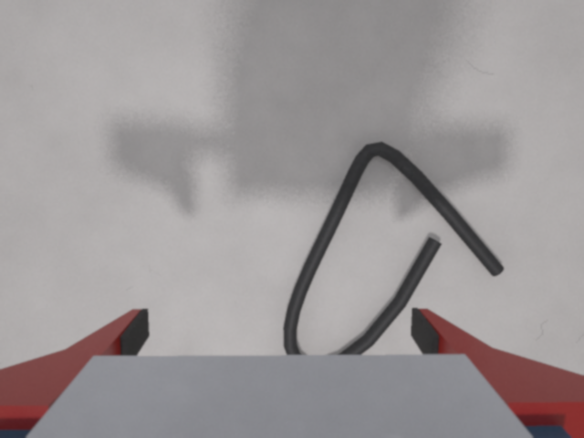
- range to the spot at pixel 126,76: 0.22 m
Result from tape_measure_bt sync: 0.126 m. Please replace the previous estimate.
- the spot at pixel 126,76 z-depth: 0.126 m
